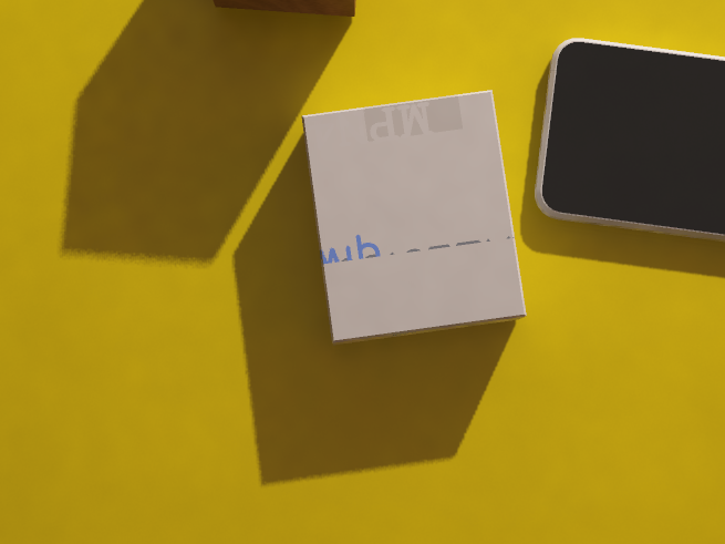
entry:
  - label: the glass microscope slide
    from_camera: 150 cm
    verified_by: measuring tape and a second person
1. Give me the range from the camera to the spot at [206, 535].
50 cm
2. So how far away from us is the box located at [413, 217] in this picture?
48.2 cm
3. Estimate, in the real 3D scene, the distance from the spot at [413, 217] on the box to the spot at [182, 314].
9.8 cm
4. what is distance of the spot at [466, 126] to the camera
48.5 cm
